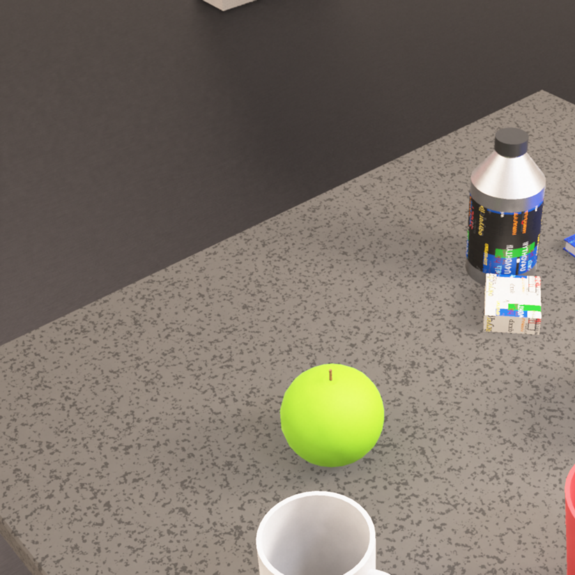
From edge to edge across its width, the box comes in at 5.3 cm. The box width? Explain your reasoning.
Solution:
Physical size ≈ 5.3 cm, as given
So the width is 5.3 cm.
